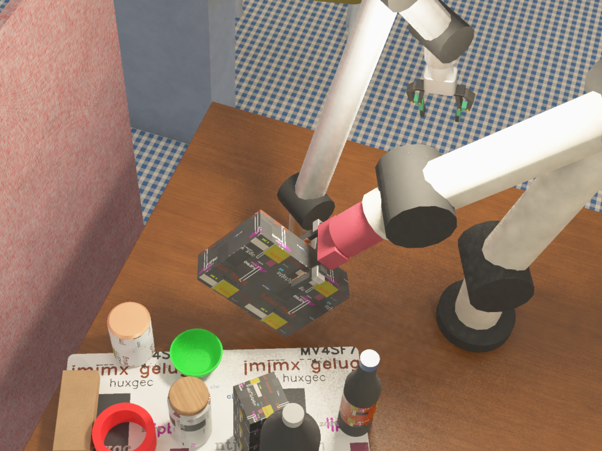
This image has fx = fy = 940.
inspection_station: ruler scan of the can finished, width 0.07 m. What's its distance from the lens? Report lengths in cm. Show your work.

True size = 7.0 cm (given)
Opposite edges: (111, 338), (152, 329)
Size in pixels = sqrt((152 - 111)^2 + (338 - 329)^2) = 42 px
Depth = focal length * true size / size in pixels = 940 * 7.0 / 42 = 156.7 cm
